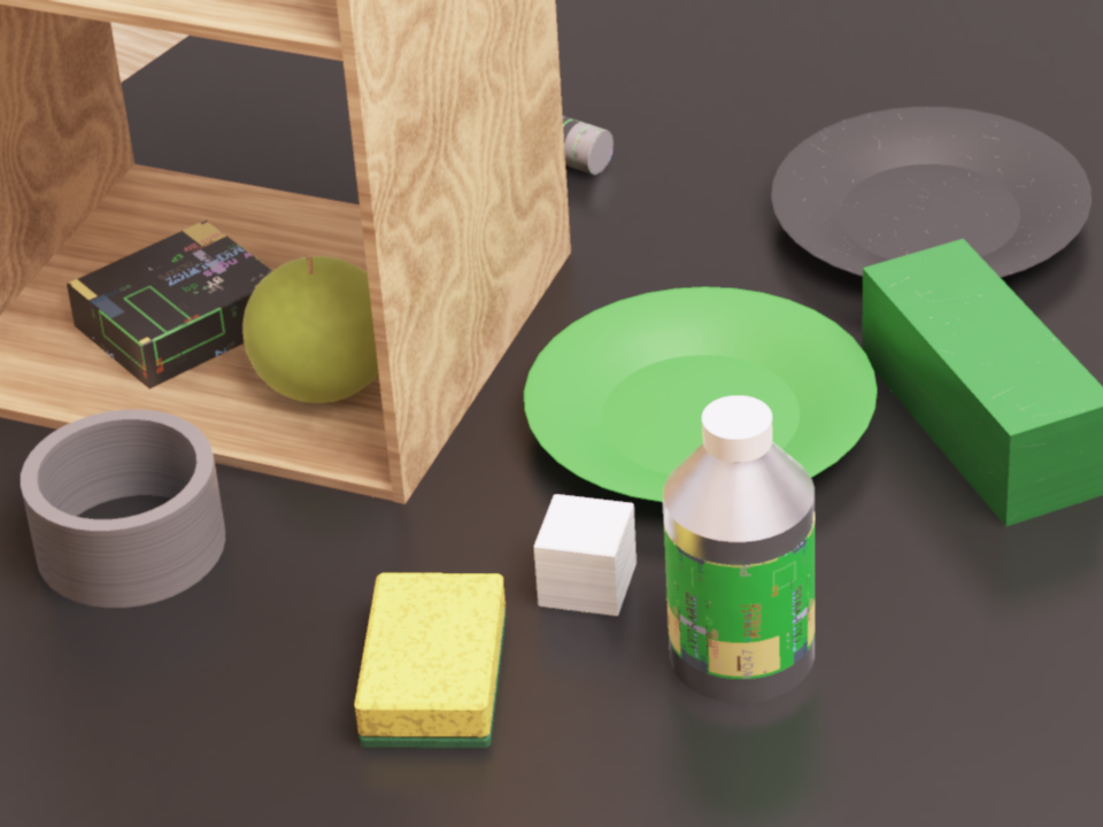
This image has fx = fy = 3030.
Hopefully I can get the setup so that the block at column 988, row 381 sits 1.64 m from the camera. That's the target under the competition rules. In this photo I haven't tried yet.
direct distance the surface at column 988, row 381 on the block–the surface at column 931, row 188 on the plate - 0.25 m
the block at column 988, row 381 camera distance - 1.46 m
